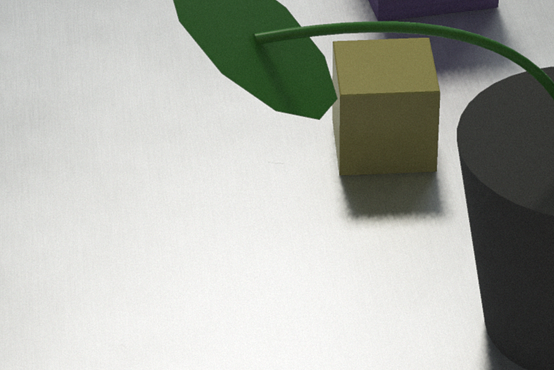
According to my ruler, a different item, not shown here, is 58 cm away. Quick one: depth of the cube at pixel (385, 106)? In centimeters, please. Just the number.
86.8
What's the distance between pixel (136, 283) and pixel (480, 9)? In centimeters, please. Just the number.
26.8
